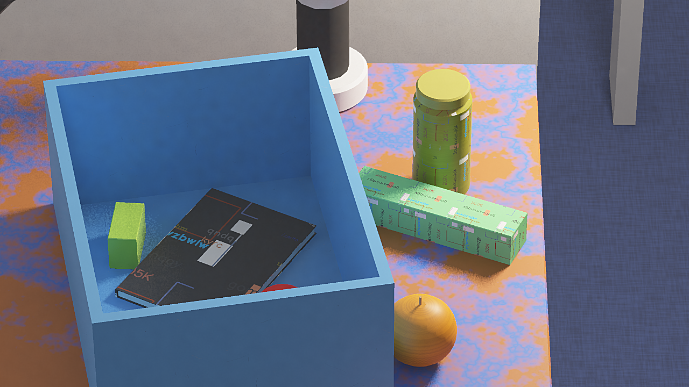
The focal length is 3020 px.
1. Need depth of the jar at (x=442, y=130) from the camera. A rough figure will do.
327 cm.
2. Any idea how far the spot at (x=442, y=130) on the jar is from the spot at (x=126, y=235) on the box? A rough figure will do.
36 cm.
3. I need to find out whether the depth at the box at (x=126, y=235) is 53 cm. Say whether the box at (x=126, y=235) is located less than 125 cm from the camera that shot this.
No.
